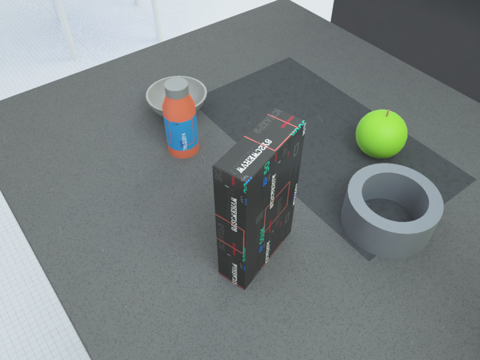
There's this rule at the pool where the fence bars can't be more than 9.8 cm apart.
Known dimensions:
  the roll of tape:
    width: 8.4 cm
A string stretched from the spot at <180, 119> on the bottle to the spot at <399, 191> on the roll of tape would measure 24.2 cm.
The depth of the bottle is 47.6 cm.
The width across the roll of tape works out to 8.4 cm.
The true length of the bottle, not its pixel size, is 9.4 cm.
